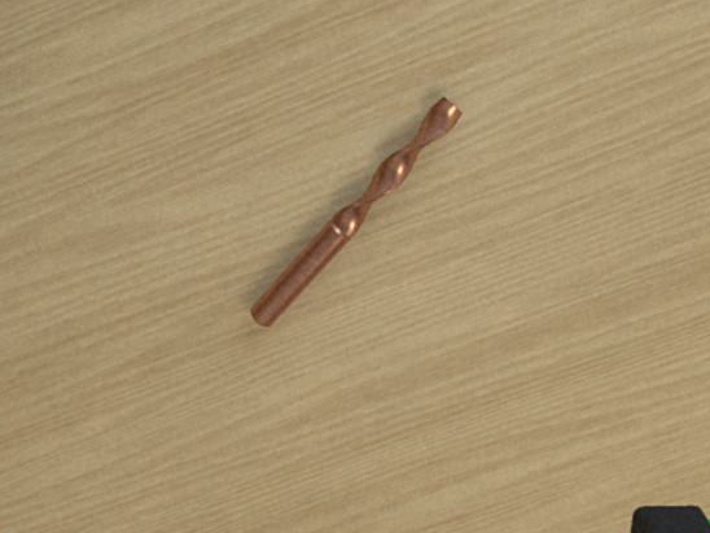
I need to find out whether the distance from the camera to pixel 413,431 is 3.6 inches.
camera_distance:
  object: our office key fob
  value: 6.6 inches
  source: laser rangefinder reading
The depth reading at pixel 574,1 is 10.4 inches.
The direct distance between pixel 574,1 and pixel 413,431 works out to 7.4 inches.
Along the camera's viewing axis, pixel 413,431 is 13.1 inches out.
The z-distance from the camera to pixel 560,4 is 10.4 inches.
